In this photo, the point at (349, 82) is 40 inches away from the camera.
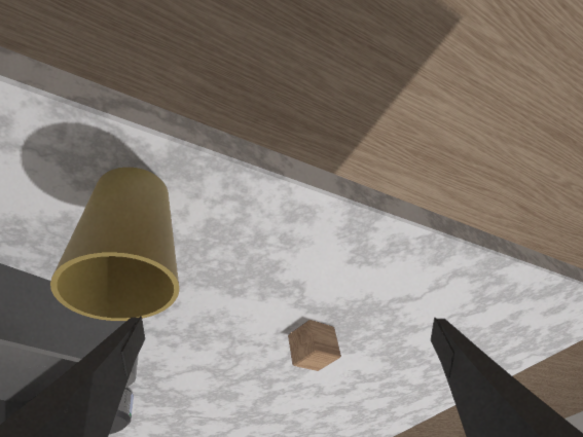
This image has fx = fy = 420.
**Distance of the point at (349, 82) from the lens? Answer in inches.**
40 inches

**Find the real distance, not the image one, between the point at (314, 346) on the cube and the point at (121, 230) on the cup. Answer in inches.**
10.3 inches

